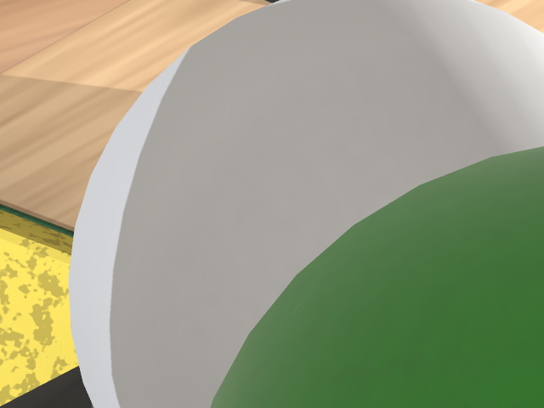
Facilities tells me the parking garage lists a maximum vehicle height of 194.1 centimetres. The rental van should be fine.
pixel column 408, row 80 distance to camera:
3.1 centimetres
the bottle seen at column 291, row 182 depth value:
2.7 centimetres
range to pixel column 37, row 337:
14 centimetres
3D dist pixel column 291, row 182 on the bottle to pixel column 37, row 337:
13.7 centimetres
